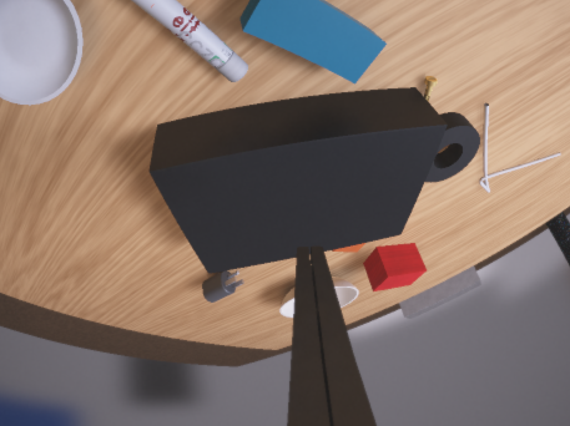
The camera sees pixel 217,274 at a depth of 36.9cm.
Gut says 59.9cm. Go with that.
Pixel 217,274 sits 36.9cm from the camera.
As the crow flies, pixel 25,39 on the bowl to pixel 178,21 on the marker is 9.8cm.
